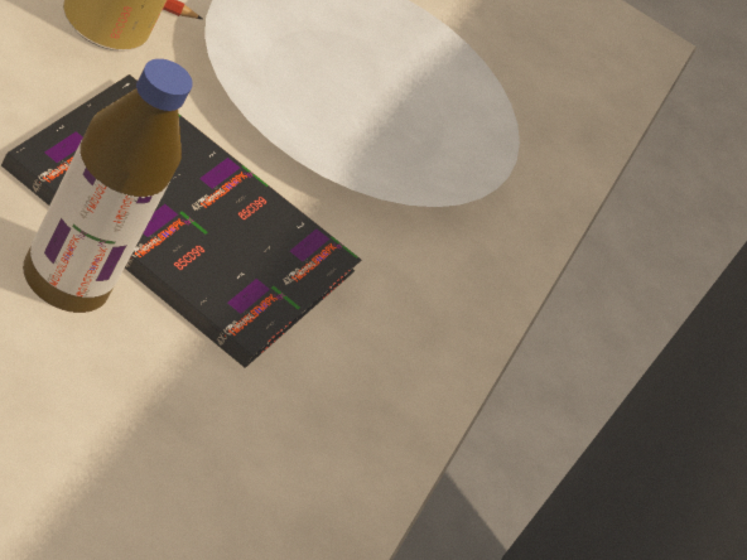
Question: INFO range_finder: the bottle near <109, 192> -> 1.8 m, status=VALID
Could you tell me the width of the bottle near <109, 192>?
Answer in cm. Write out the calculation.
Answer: Depth: about 180.0 cm (as stated)
Opposite edges: (71, 163), (156, 205)
Size in the image = sqrt((156 - 71)^2 + (205 - 163)^2) = 95 px
Focal length: about 2240 px
Actual size = depth * size in the image / focal length = 180.0 * 95 / 2240 = 7.6 cm
